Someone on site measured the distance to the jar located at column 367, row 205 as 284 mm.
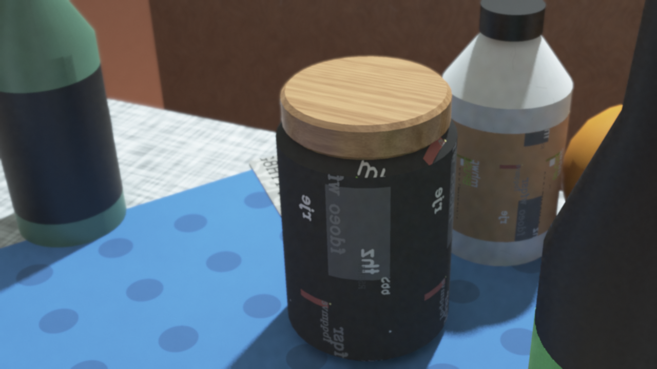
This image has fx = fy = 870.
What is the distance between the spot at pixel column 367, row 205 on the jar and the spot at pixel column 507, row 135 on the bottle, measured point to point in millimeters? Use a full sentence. The 3D distance between the spot at pixel column 367, row 205 on the jar and the spot at pixel column 507, row 135 on the bottle comes to 85 millimetres.
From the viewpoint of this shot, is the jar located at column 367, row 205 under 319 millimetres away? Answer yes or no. Yes.
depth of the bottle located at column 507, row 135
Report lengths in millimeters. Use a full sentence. The range from the camera to the bottle located at column 507, row 135 is 341 millimetres.
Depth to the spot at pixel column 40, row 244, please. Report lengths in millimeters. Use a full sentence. Measured from the camera, the spot at pixel column 40, row 244 is 397 millimetres away.
